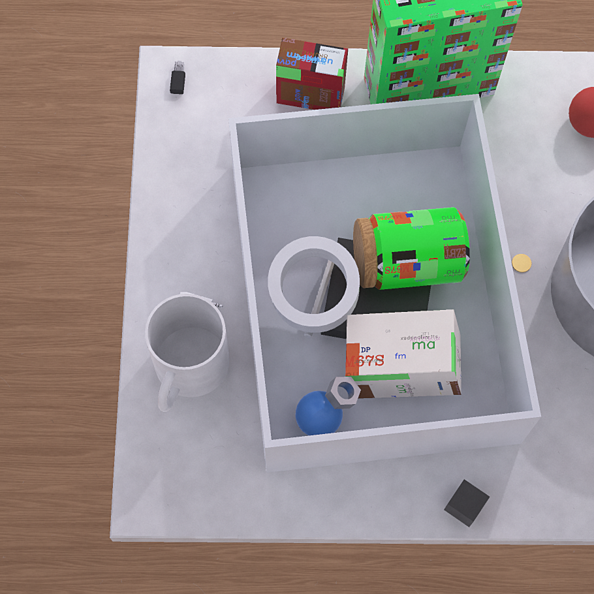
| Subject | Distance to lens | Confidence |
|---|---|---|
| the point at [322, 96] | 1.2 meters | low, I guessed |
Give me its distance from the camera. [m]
The camera is 1.56 meters from the point at [322, 96].
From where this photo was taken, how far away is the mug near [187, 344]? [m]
Estimated at 1.48 meters.
